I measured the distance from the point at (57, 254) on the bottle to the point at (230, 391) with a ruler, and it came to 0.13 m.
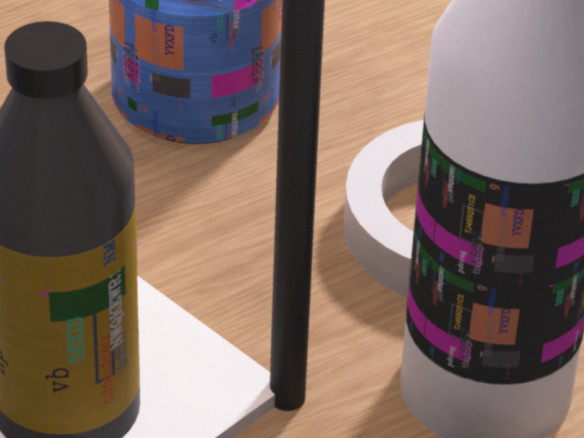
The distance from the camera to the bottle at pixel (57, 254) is 0.754 m.
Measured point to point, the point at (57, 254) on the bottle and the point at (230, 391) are 0.13 m apart.
